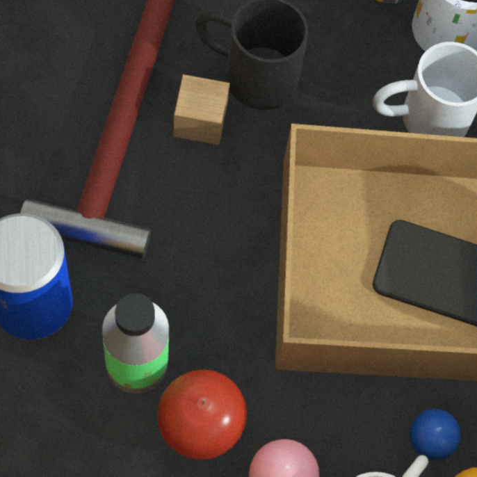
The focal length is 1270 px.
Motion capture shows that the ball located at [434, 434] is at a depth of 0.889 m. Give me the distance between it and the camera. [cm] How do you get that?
Depth ≈ 88.9 cm (your figure)
So the depth is 88.9 cm.
